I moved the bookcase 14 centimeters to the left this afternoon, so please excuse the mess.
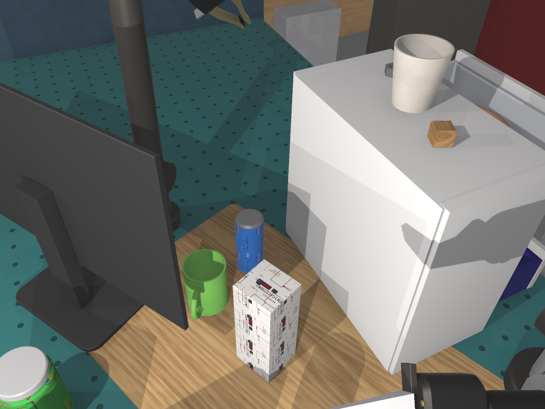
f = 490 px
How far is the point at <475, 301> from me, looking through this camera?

79.3 centimeters.

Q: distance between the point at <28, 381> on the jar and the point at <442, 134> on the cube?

64.1 centimeters.

